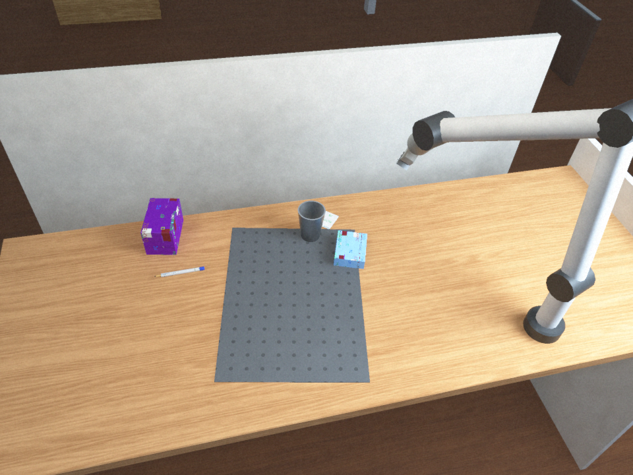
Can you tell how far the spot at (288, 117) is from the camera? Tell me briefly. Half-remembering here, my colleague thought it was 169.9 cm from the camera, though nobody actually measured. 153.8 cm from the camera.
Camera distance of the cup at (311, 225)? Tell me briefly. Roughly 125.8 cm from the viewpoint.
